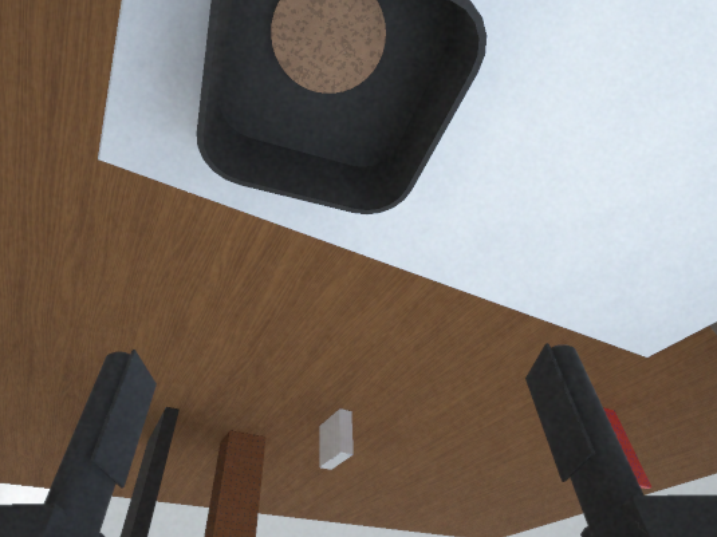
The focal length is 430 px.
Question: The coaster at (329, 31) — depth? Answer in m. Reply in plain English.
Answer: Approximately 0.322 m.

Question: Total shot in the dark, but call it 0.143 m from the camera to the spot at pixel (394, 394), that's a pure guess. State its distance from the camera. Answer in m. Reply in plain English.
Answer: The camera is 2.527 m from the spot at pixel (394, 394).

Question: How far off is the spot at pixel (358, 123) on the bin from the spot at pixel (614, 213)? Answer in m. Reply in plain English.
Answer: Just about 0.309 m.

